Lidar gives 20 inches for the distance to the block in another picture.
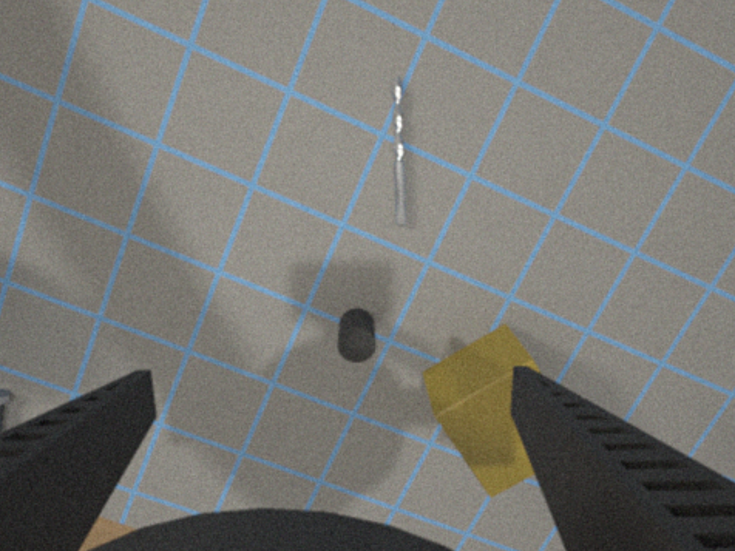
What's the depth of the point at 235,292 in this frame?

Around 9.6 inches.

